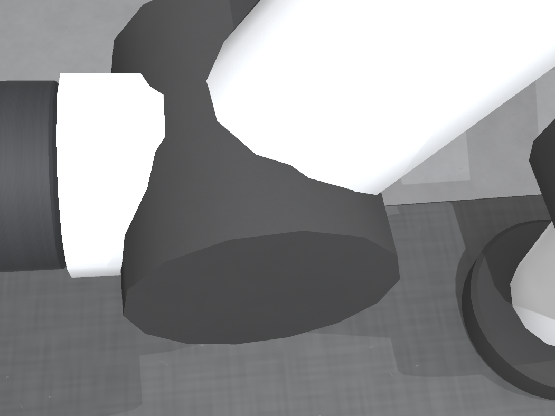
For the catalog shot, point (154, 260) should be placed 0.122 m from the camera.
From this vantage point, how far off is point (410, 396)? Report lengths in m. About 0.526 m from the camera.
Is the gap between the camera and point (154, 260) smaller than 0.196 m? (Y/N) N
